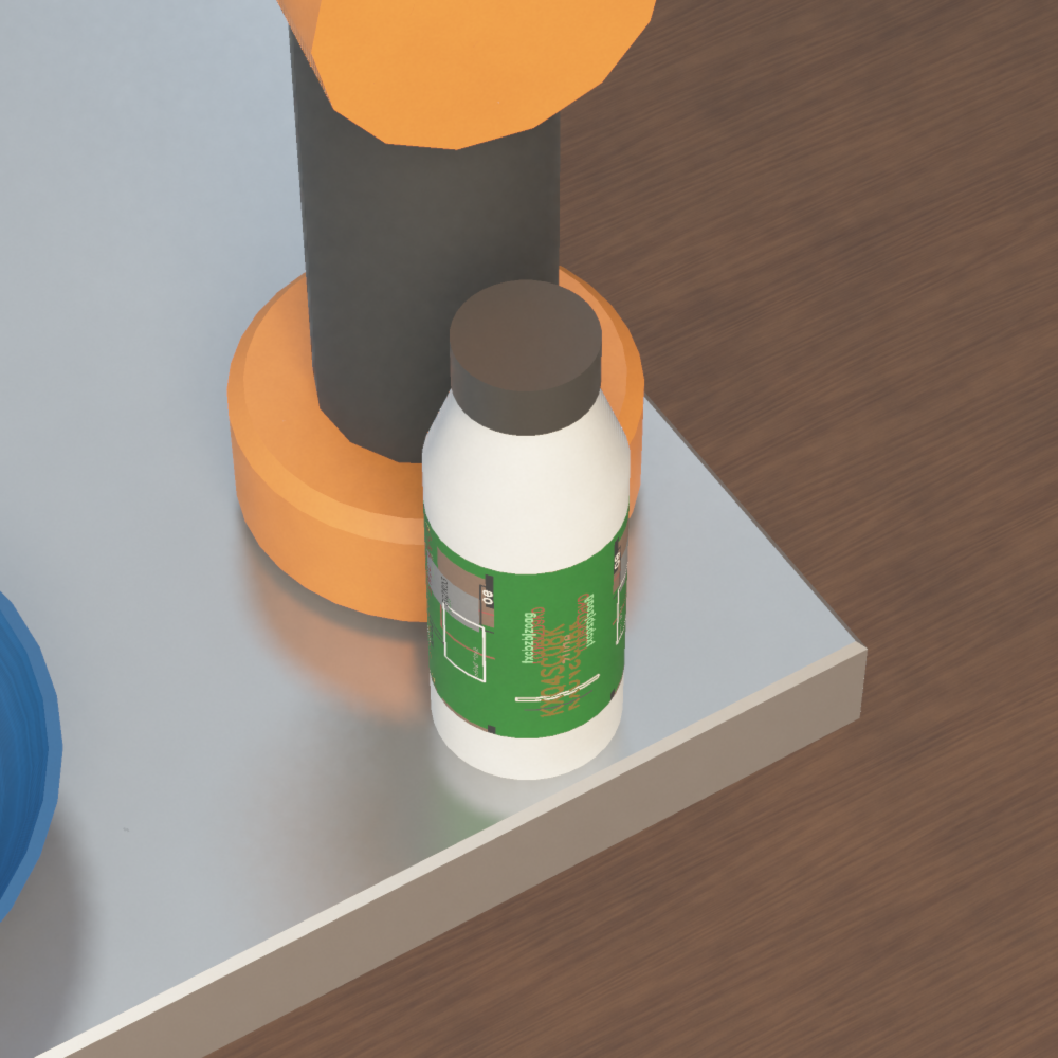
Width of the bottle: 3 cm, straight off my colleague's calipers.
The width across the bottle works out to 3 cm.
